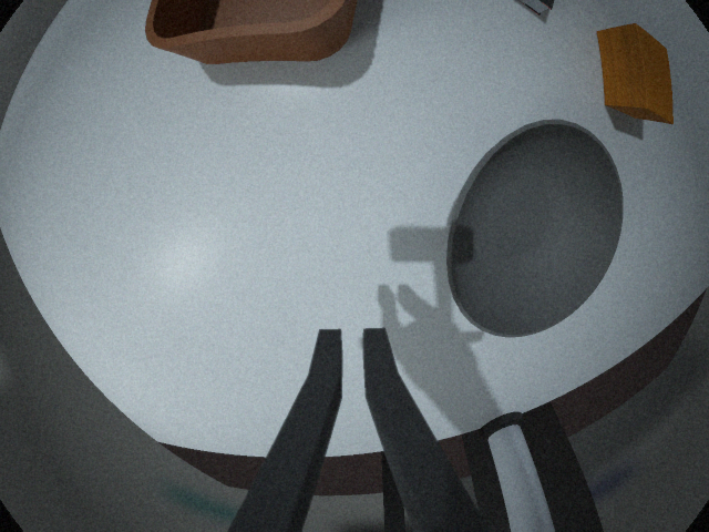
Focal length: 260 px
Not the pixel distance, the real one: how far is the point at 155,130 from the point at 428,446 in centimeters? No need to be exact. About 27 centimetres.
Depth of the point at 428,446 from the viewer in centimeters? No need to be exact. 6 centimetres.
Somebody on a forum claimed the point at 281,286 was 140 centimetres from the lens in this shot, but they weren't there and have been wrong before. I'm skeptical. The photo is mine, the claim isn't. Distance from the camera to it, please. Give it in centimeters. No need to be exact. Approximately 23 centimetres.
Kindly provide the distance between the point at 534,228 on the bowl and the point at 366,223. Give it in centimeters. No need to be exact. Around 15 centimetres.
